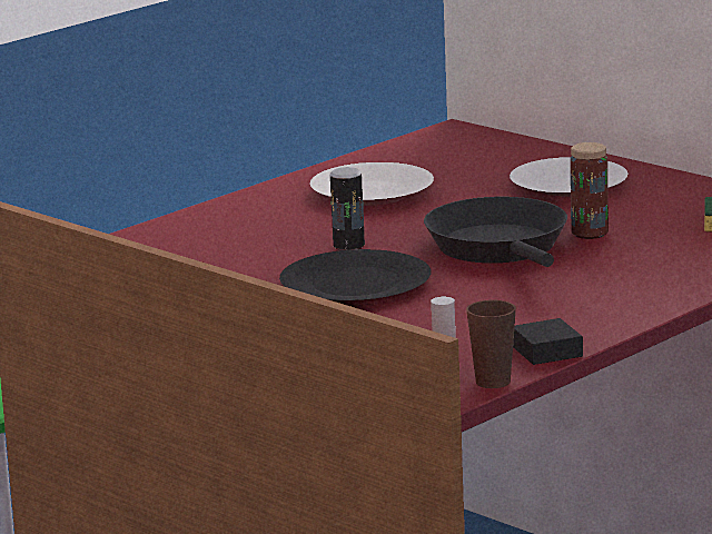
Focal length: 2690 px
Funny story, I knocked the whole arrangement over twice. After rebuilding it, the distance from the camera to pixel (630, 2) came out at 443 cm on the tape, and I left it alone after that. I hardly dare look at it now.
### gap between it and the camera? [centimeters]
443 cm.

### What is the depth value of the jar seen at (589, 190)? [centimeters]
Around 411 cm.

